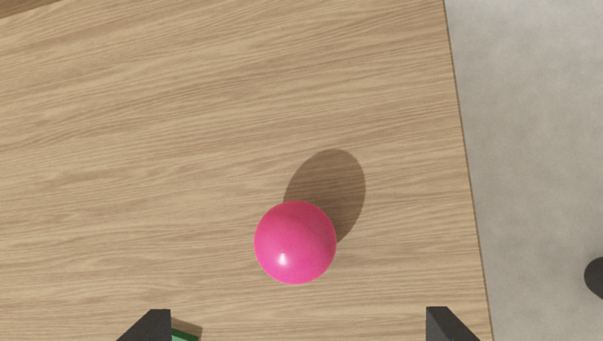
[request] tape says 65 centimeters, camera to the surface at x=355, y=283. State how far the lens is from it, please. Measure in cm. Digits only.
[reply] 65
